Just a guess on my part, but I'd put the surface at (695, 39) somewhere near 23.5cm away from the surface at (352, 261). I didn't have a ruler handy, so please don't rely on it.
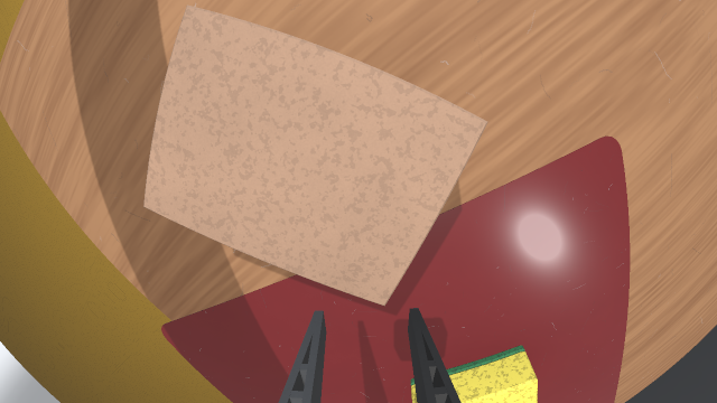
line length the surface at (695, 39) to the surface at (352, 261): 28.5cm
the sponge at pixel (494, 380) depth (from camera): 21.3cm
